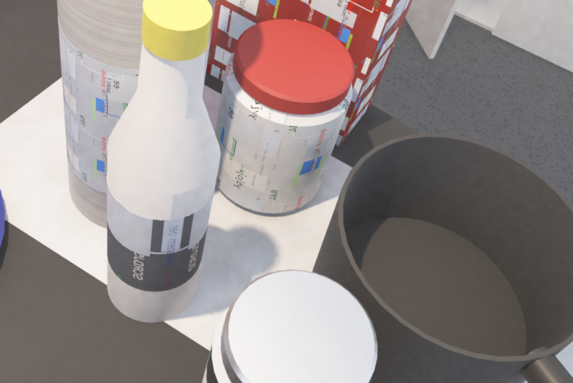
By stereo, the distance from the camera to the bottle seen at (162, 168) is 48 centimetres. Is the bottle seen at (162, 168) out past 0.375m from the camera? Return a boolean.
True

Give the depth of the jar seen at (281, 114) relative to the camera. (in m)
0.623

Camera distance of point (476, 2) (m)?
2.769

